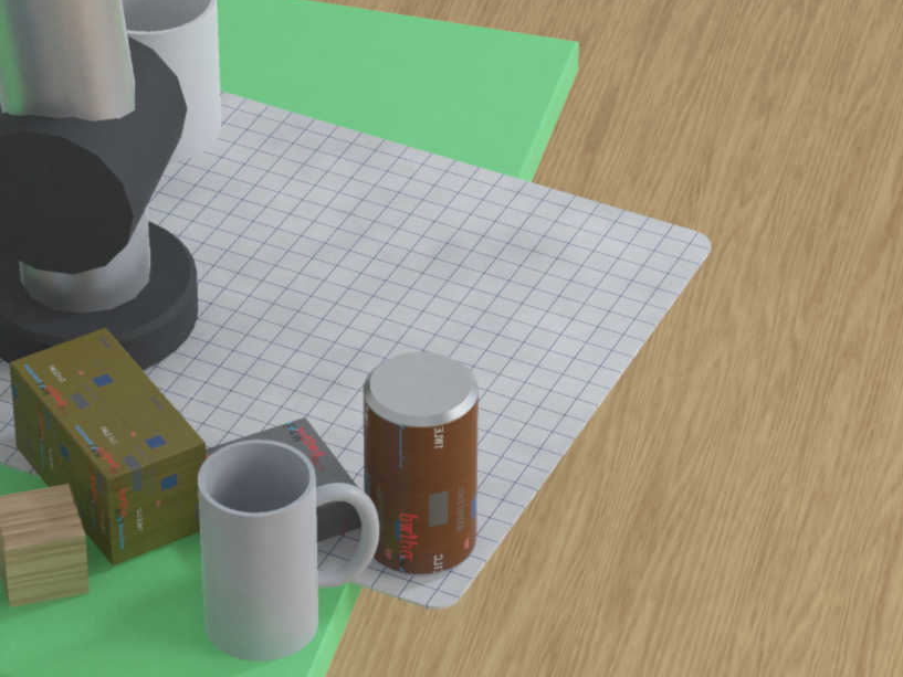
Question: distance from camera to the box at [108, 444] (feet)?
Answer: 7.3 ft

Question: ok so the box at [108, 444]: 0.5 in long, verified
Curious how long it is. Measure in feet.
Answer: It looks closer to 0.5 ft, so I'd double-check that 0.5 in.

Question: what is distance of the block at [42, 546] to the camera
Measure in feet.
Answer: 7.2 ft

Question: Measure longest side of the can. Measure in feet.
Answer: 0.4 ft

